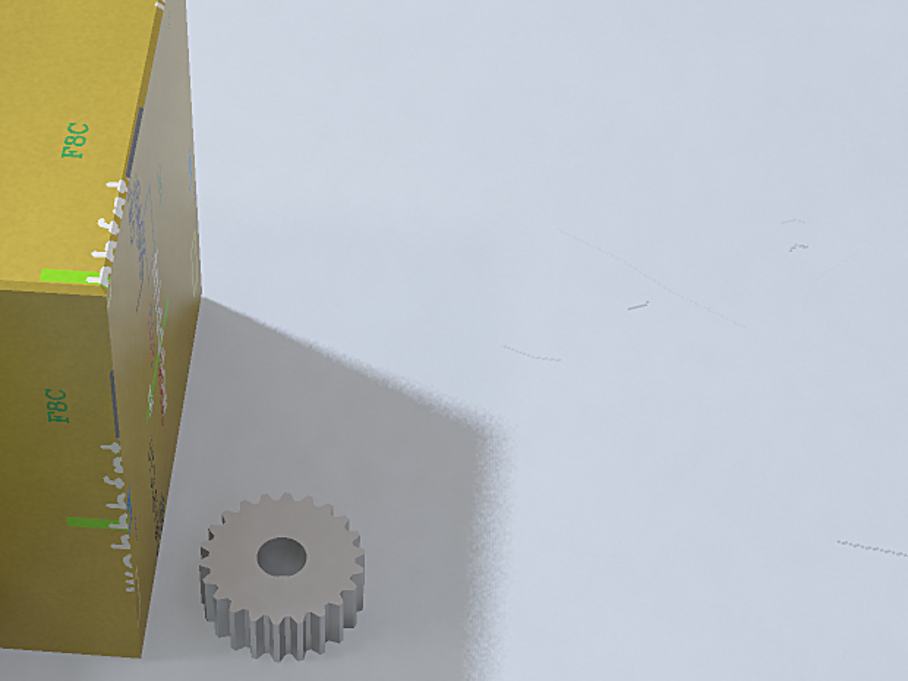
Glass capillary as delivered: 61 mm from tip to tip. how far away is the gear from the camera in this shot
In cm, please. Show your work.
Actual span ≈ 2.2 cm
Endpoints: (201, 577), (363, 577)
Apparent span = 363 − 201 = 162 px
Focal length ≈ 2610 px
Distance = focal length × actual span ÷ apparent span = 2610 × 2.2 ÷ 162 = 35.4 cm
